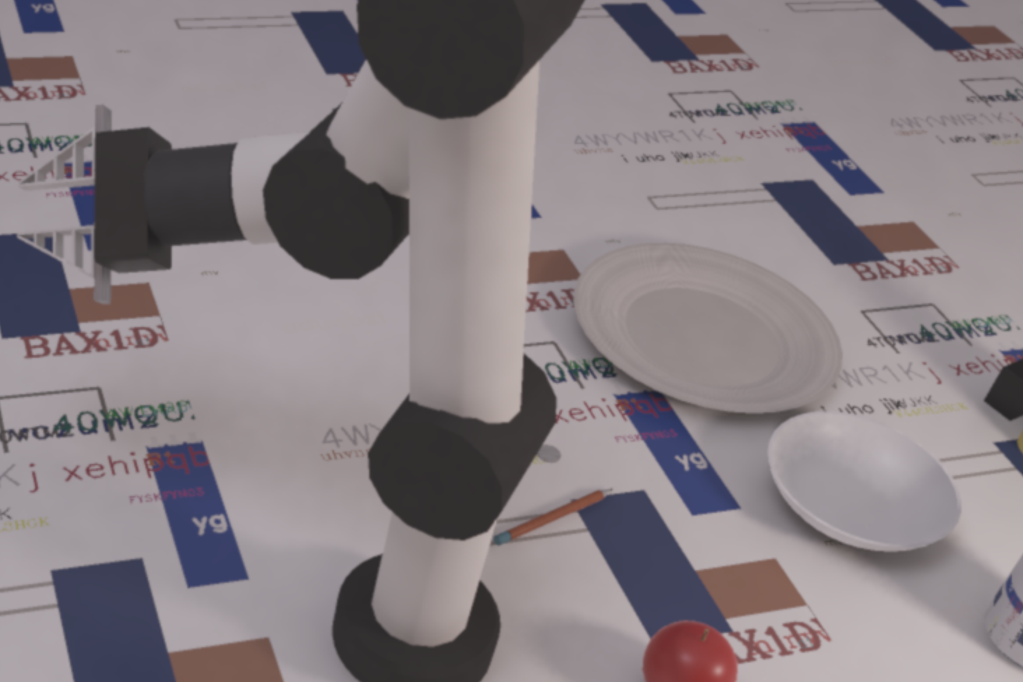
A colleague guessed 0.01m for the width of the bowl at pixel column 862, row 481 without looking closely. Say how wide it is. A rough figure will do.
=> Probably around 0.15m.
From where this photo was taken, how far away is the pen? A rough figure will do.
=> Somewhere near 1.07m.
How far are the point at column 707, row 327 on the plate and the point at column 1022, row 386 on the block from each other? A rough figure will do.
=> roughly 0.26m
